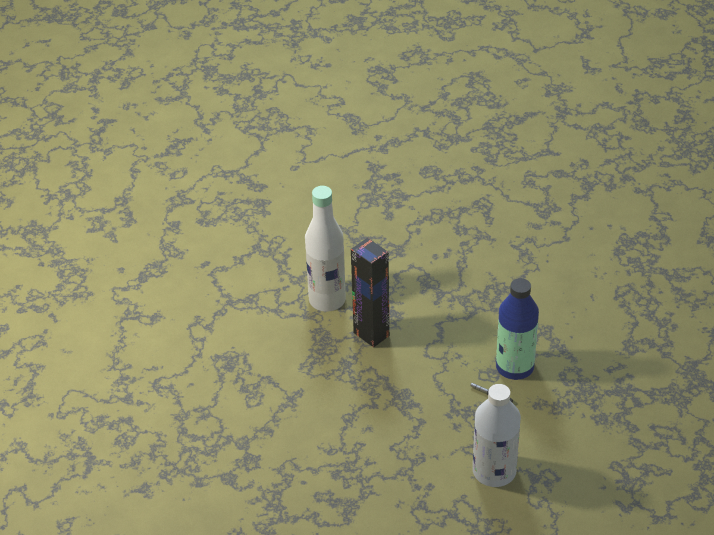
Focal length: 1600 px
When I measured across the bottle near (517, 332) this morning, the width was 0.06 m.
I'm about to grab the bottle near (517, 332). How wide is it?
0.06 m

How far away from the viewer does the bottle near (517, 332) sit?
2.48 m

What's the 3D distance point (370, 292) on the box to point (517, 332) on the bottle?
0.24 m

